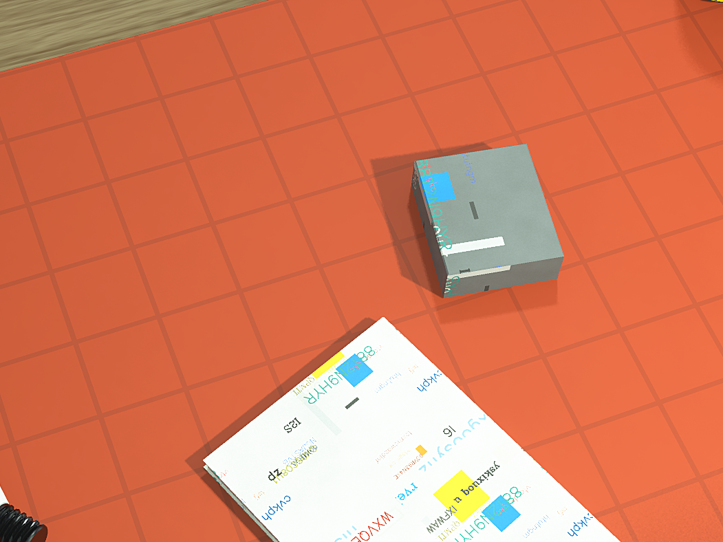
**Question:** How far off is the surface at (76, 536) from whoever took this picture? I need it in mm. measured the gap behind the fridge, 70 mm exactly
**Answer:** 892

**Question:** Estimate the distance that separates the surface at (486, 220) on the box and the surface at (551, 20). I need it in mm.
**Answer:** 190

